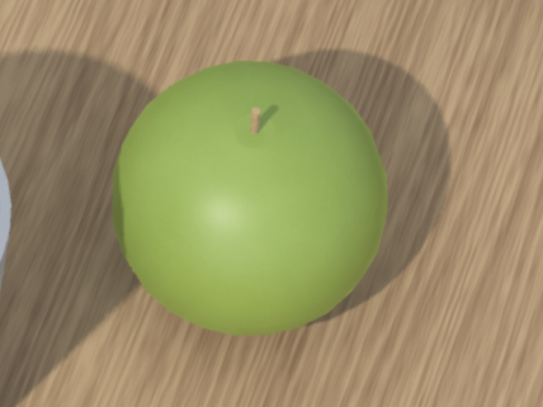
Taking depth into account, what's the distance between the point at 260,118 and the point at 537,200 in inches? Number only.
5
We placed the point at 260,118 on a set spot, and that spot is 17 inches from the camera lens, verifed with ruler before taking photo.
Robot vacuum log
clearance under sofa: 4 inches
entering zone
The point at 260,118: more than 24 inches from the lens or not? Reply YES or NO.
NO
